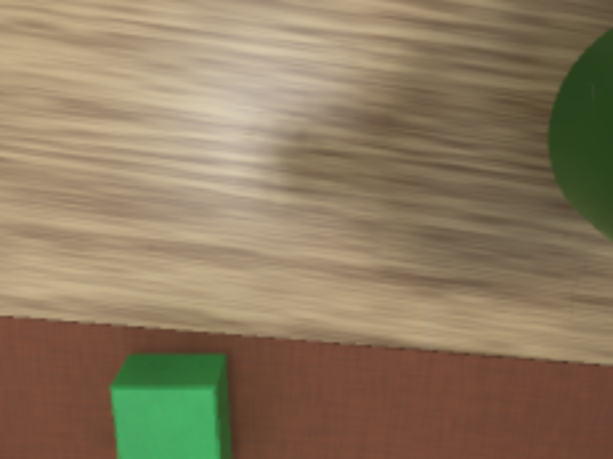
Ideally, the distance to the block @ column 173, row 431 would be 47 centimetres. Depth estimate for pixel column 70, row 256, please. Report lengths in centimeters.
26.9
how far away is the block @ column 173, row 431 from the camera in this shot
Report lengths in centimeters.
25.7
